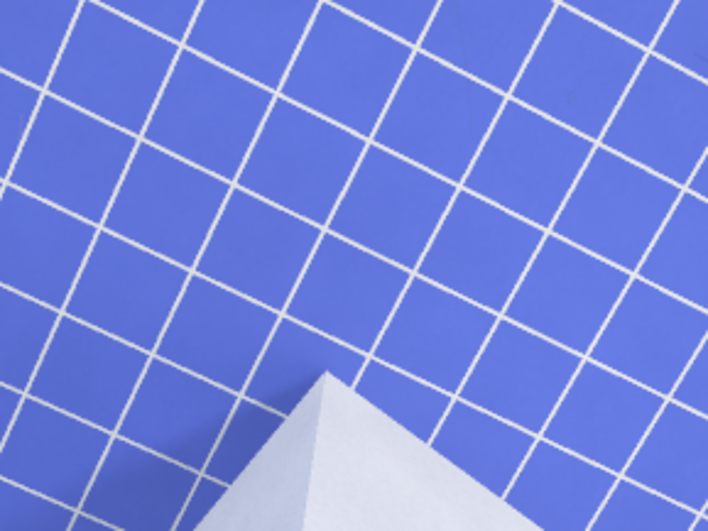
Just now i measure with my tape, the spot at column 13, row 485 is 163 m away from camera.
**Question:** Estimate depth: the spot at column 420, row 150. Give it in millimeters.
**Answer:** I'd say 151 mm.

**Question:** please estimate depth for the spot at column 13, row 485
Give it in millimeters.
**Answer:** About 163 mm, going by the photo. Is 163 m a typo?

